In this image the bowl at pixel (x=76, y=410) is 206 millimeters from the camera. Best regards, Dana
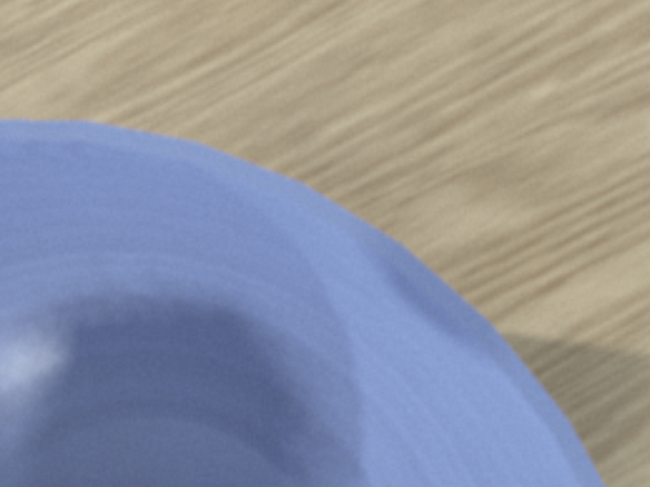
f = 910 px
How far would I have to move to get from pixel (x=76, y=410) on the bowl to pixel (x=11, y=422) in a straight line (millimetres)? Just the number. 14
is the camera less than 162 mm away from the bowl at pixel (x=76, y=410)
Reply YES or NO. NO.
